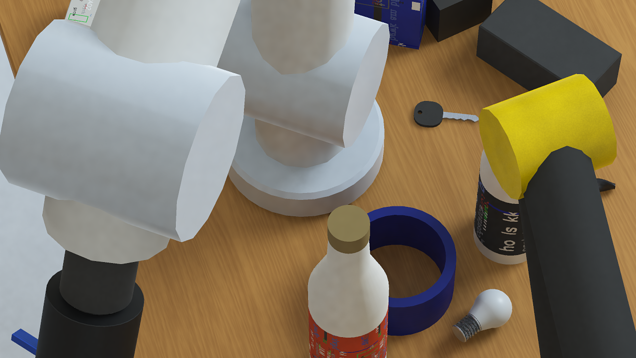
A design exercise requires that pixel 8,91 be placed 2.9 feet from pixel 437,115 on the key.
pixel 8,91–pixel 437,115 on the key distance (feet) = 3.4
